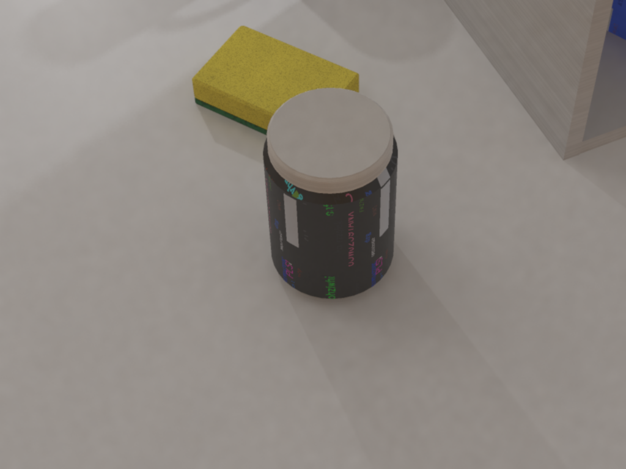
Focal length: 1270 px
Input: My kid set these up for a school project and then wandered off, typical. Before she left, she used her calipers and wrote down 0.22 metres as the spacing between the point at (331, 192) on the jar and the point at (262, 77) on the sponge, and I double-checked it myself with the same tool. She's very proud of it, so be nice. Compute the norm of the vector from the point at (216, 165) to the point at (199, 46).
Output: Around 0.132 metres.
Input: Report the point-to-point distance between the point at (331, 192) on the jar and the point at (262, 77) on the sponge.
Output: 0.22 metres.
